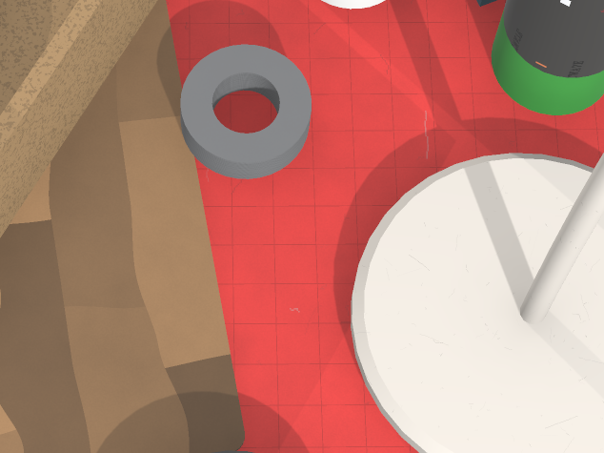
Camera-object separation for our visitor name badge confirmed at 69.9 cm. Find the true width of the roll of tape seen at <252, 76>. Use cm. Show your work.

Distance ≈ 87.9 cm
Endpoints: (180, 112), (311, 112)
Span in pixels = 311 - 180 = 131 px
Focal length ≈ 1870 px
True span = distance * span in pixels / focal length = 87.9 * 131 / 1870 = 6.2 cm
